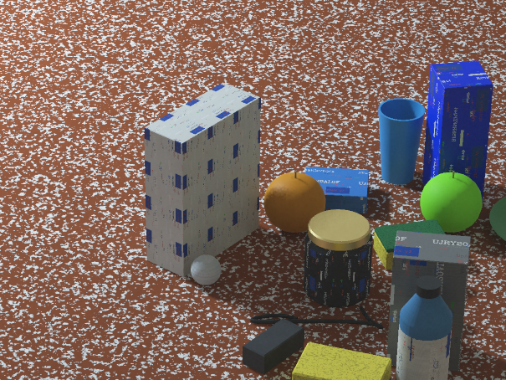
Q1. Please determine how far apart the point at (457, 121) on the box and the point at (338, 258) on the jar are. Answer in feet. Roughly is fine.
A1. 1 foot.

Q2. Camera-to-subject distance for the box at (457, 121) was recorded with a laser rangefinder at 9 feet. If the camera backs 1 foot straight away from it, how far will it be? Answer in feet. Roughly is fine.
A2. 10 feet.

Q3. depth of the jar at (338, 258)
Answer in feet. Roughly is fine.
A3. 8 feet.

